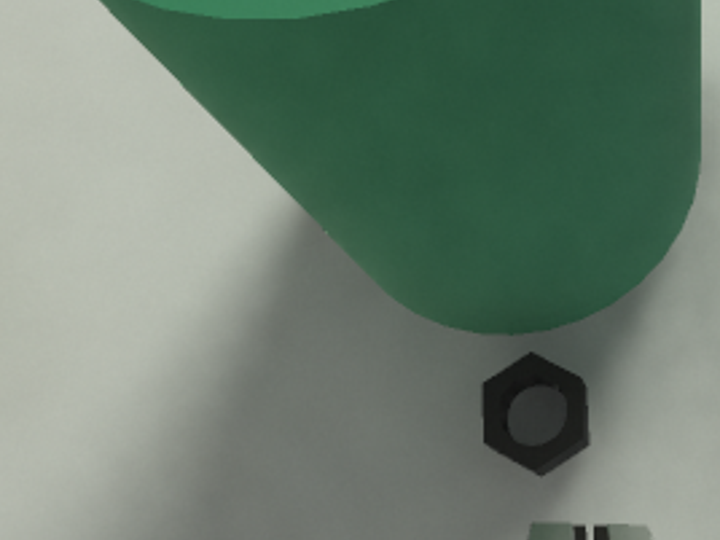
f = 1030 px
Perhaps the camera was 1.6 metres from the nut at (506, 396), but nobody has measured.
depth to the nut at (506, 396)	0.169 metres.
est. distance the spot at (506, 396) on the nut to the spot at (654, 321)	0.028 metres.
